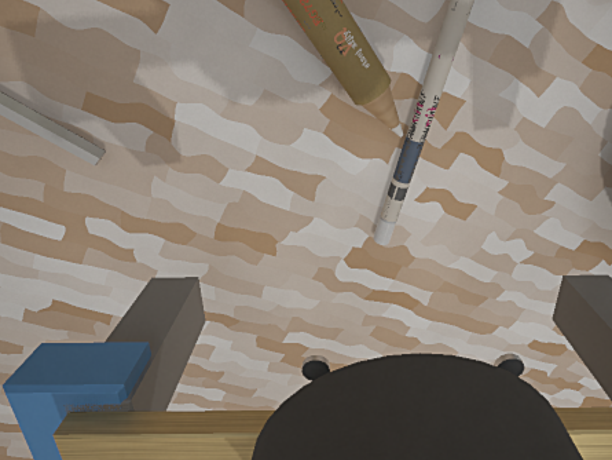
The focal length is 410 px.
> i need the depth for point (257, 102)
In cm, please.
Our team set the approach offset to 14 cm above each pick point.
15.2 cm.
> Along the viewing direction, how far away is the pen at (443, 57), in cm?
Depth: 13.7 cm.
